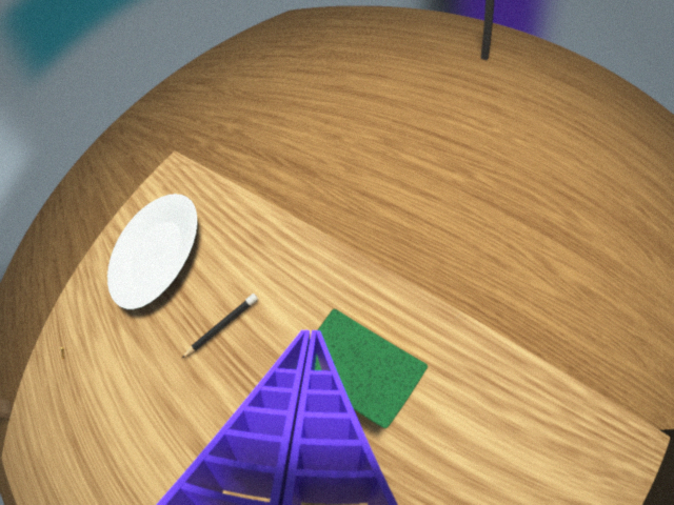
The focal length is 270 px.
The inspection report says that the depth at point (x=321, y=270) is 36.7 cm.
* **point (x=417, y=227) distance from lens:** 144.9 cm
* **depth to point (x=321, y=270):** 36.7 cm
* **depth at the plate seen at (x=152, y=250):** 44.3 cm
